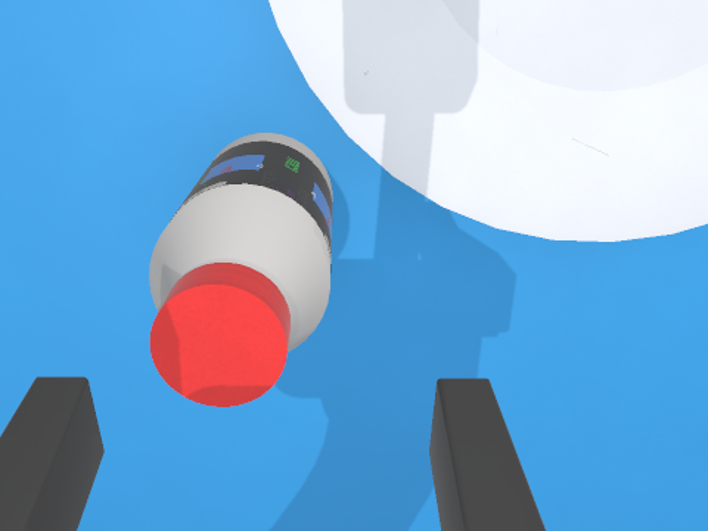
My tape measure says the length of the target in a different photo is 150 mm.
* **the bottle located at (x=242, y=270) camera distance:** 162 mm
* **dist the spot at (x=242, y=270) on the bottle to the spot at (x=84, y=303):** 146 mm
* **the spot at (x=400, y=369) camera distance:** 296 mm
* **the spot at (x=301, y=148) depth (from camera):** 255 mm
